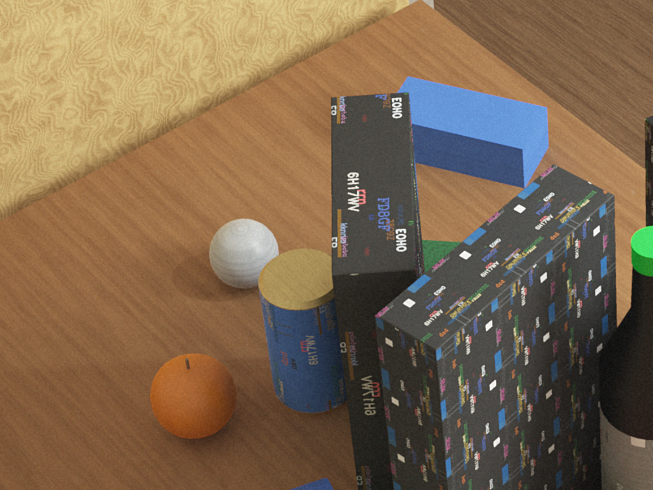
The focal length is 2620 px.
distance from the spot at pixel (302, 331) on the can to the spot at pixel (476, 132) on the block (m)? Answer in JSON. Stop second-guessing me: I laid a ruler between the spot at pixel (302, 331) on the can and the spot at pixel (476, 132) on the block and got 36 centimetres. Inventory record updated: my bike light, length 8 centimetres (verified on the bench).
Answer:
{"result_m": 0.36}
